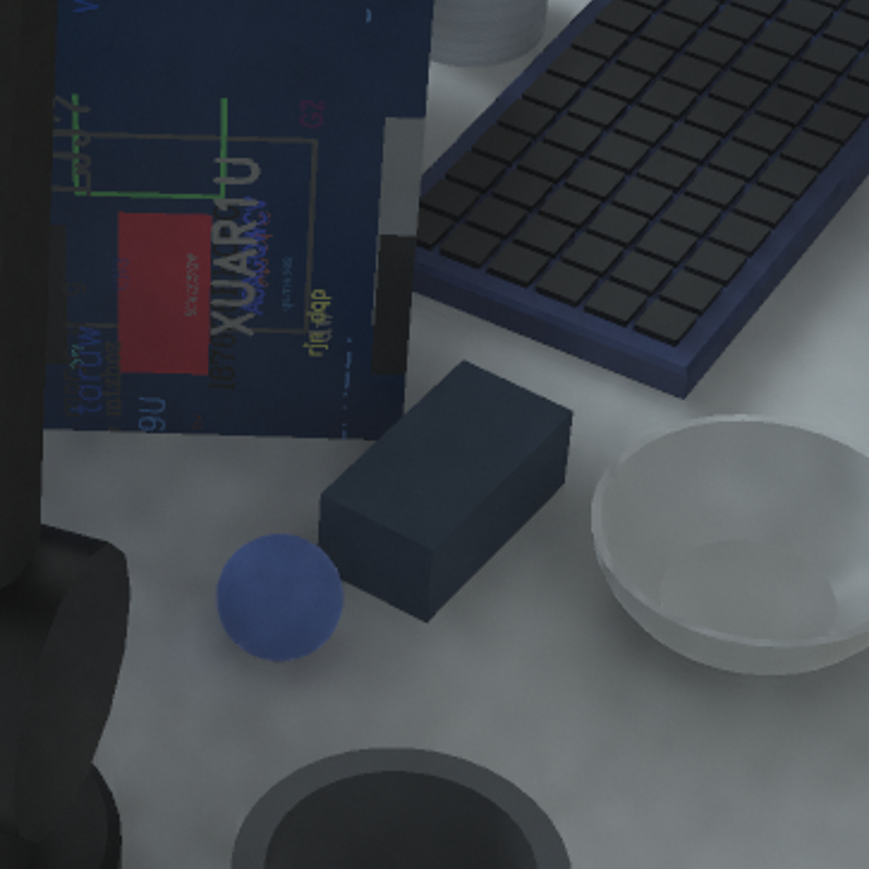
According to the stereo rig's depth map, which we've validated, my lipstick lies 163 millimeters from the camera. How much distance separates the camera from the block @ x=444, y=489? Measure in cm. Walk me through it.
True size: about 5.2 cm
Endpoints: (390, 429), (504, 542)
Size in the image = sqrt((504 - 390)^2 + (542 - 429)^2) = 161 px
Focal length: about 3400 px
Distance = focal length * true size / size in the image = 3400 * 5.2 / 161 = 109.8 cm
